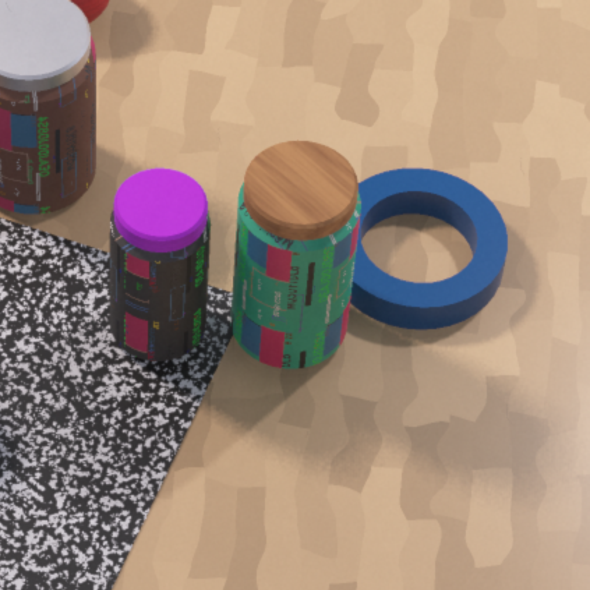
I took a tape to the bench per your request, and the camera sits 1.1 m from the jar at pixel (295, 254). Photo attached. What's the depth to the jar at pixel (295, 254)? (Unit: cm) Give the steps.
Depth ≈ 110.0 cm (given)
There's nothing to calculate: the depth is 110.0 cm.
